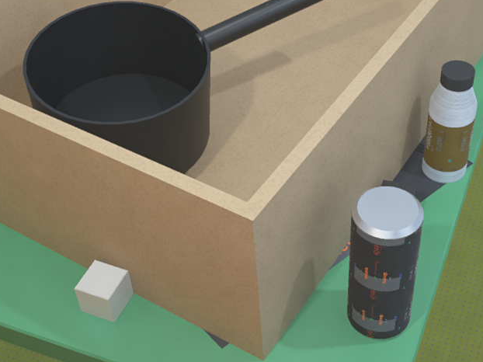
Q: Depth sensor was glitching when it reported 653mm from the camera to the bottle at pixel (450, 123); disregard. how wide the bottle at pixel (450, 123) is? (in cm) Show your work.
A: Depth ≈ 76.8 cm
Opposite edges: (428, 117), (473, 125)
Size in pixels = √((473 - 428)² + (125 - 117)²) = 46 px
Focal length ≈ 820 px
Physical size = depth × size in pixels / focal length = 76.8 × 46 / 820 = 4.3 cm
